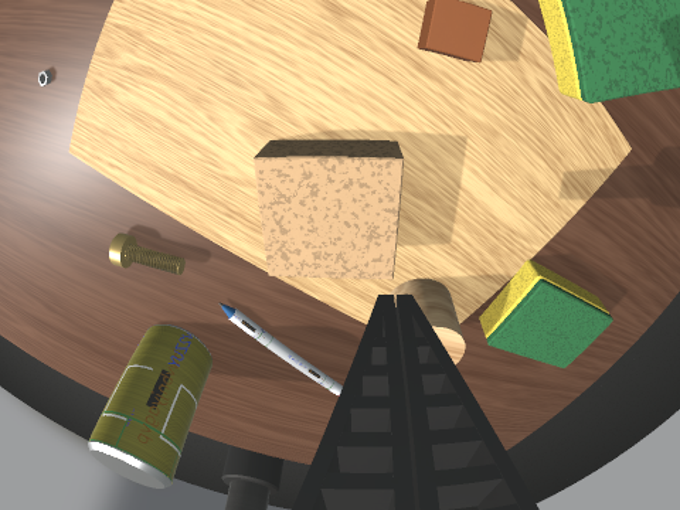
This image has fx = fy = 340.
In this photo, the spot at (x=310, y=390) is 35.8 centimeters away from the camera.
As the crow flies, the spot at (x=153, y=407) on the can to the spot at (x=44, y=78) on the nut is 28.9 centimeters.
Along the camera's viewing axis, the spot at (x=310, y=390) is 35.8 centimeters out.
